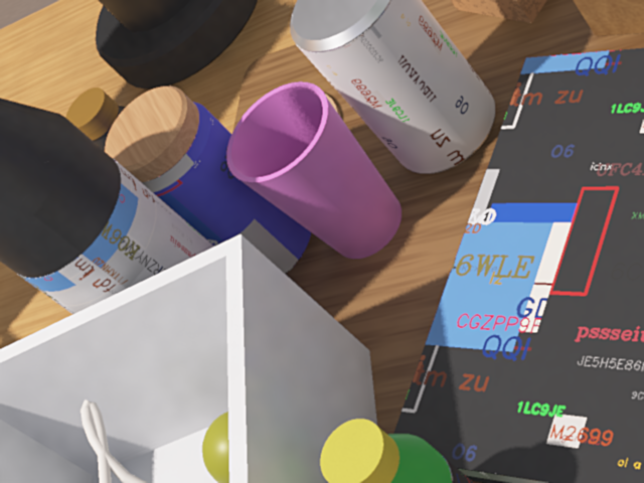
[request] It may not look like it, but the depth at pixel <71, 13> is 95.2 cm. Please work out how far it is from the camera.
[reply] 95.2 cm
